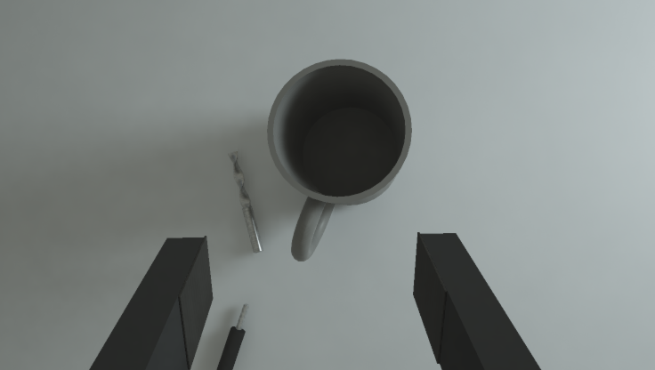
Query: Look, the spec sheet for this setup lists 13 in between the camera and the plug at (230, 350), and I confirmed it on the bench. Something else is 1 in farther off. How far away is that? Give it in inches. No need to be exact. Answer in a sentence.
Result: It works out to 14 in.
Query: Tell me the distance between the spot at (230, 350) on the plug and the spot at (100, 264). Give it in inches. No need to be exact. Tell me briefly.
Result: 5 in
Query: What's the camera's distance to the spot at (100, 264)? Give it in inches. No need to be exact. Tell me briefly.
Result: Depth: 14 in.
